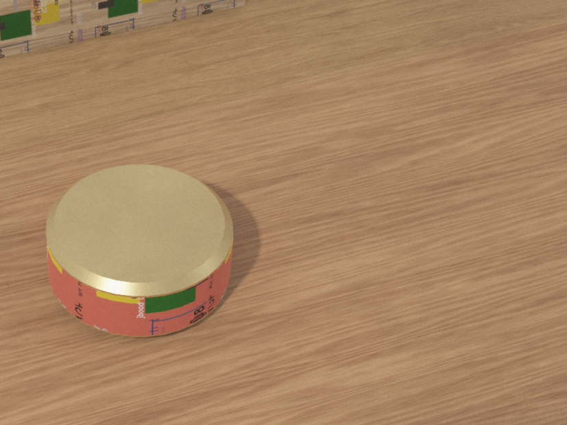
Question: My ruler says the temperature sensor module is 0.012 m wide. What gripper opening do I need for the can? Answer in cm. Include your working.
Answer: Depth ≈ 59.1 cm
Opposite edges: (46, 250), (232, 250)
Size in the image = 232 - 46 = 186 px
Focal length ≈ 1330 px
Actual size = depth * size in the image / focal length = 59.1 * 186 / 1330 = 8.3 cm
